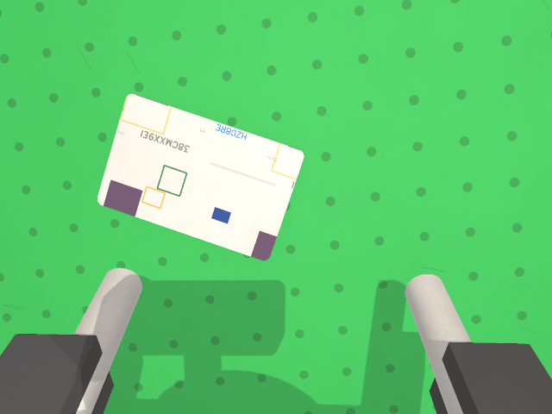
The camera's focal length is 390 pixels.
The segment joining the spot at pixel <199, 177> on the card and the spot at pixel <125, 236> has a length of 4.6 centimeters.
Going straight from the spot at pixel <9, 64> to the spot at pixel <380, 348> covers 21.9 centimeters.
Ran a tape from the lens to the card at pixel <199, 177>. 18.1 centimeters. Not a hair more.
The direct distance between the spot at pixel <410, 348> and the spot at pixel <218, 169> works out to 12.3 centimeters.
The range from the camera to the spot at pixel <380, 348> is 18.5 centimeters.
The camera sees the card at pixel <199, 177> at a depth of 18.1 centimeters.
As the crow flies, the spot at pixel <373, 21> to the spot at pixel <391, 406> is 17.7 centimeters.
